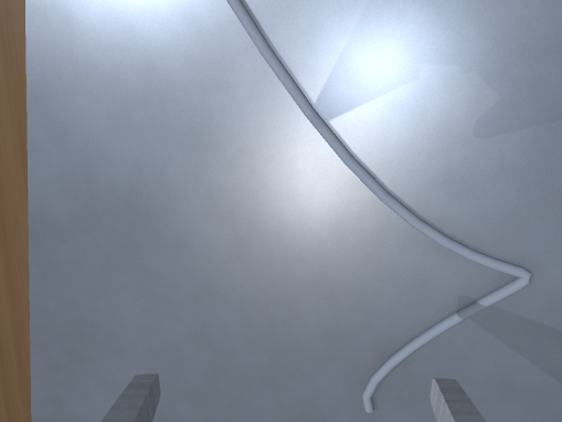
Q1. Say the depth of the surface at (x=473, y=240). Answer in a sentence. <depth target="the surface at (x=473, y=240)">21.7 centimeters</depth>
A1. That's given as 21.7 centimeters.

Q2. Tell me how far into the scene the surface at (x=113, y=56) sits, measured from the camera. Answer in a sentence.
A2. That's 22.4 centimeters.

